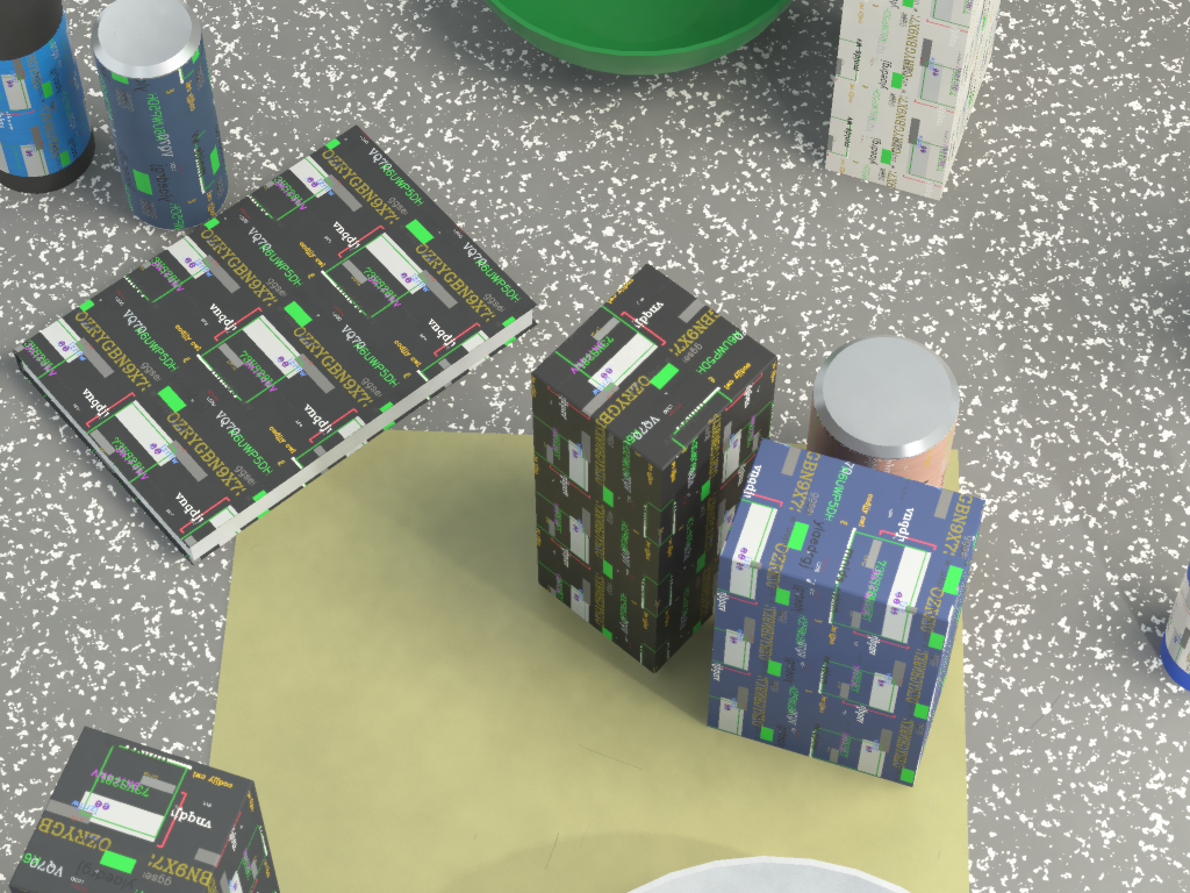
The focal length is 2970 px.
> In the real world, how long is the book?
About 0.7 ft.
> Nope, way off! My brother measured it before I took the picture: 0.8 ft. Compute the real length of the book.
0.8 ft.
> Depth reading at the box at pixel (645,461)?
About 4.6 ft.
